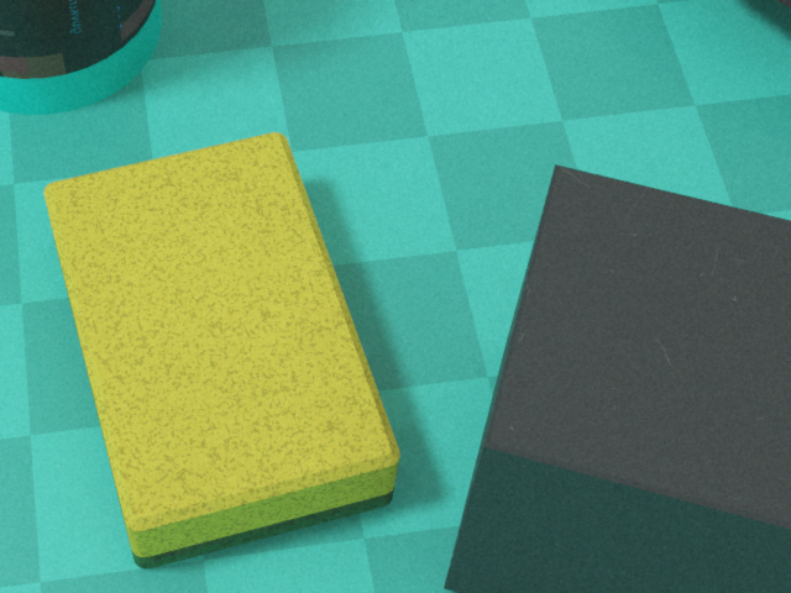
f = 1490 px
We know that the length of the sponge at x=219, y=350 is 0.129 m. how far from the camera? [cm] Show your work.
True size = 12.9 cm (given)
Edges: (178, 153), (273, 535)
Apparent size = √((273 − 178)² + (535 − 153)²) = 394 px
Distance from the camera = focal length × true size / apparent size = 1490 × 12.9 / 394 = 48.8 cm
